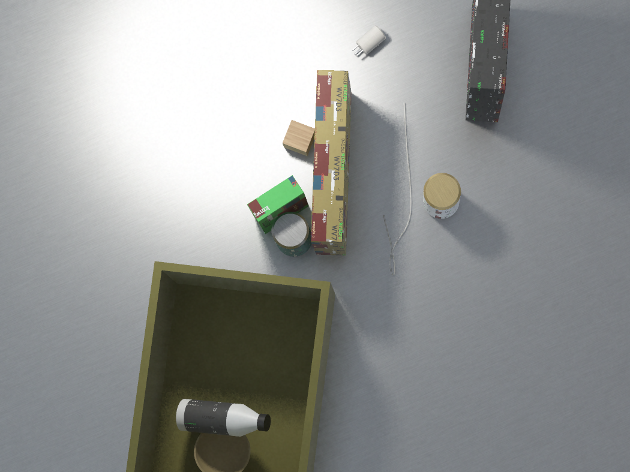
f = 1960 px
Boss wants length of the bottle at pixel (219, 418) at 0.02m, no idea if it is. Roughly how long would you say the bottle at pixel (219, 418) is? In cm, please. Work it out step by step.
Distance from the camera ≈ 340.3 cm
Edges: (176, 414), (270, 423)
Apparent size = √((270 − 176)² + (423 − 414)²) = 94 px
Real size = distance from the camera × apparent size / focal length = 340.3 × 94 / 1960 = 16.3 cm
